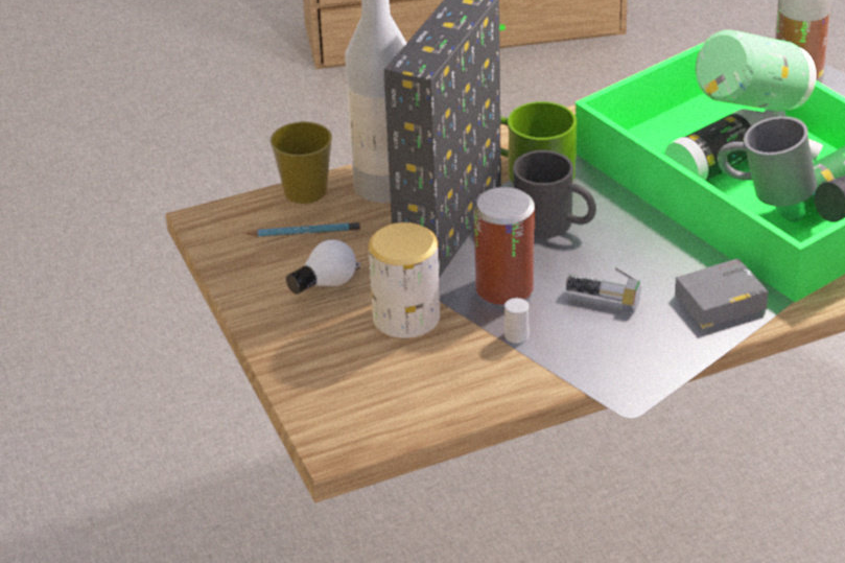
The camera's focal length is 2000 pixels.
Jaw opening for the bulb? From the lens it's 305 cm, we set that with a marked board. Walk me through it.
Distance from the camera = 305.0 cm (from the question)
Edges: (309, 258), (337, 286)
Span in the image = √((337 - 309)² + (286 - 258)²) = 40 px
Real span = distance from the camera · span in the image / focal length = 305.0 · 40 / 2000 = 6.1 cm
